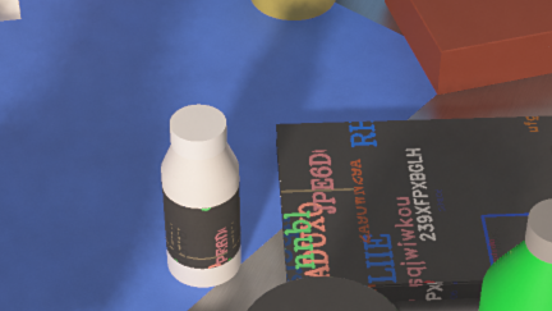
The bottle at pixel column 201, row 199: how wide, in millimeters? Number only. 41
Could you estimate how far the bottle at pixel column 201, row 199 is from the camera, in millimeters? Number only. 848
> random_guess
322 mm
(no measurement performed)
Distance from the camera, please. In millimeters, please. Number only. 848
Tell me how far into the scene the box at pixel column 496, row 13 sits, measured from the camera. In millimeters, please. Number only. 1028
